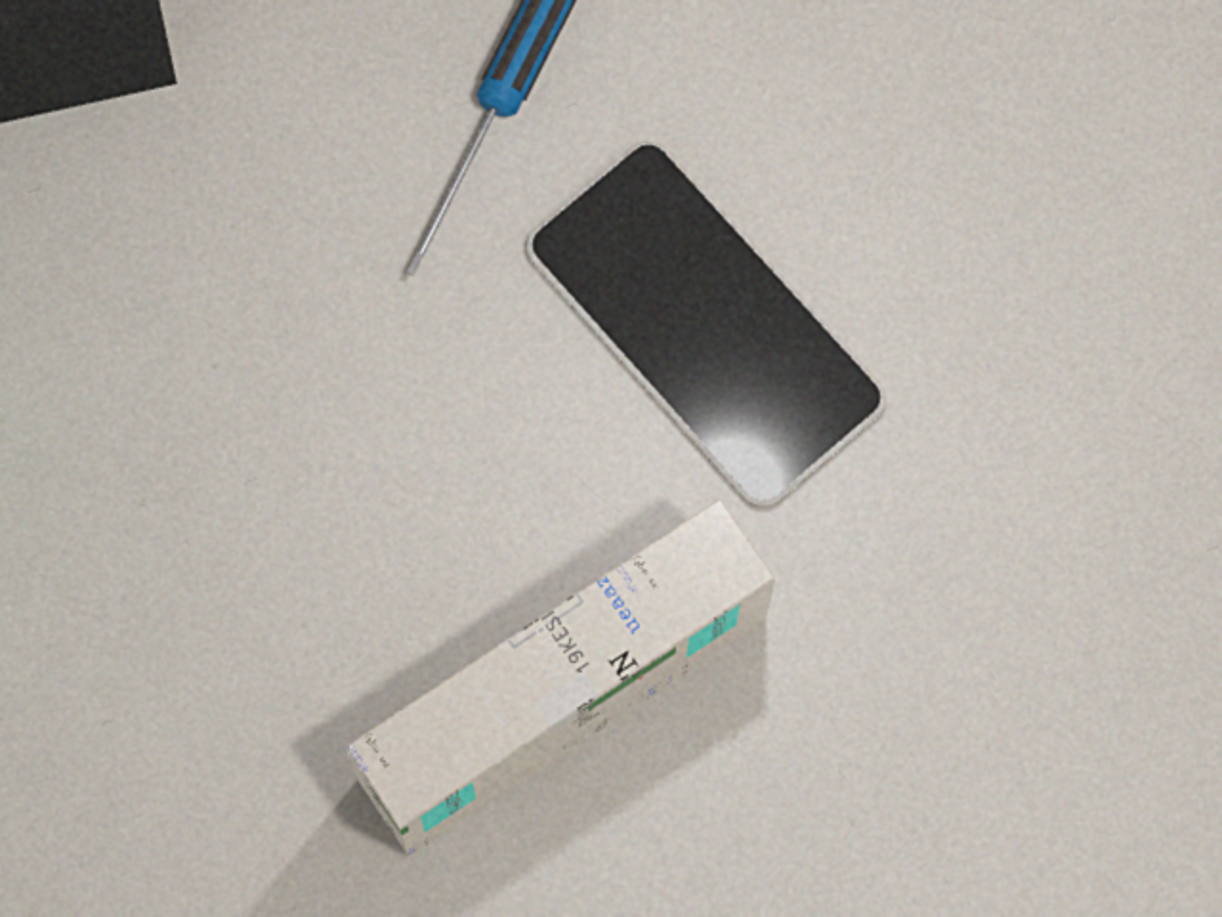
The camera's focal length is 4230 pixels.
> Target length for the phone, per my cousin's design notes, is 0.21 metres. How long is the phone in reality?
0.15 metres, roughly.
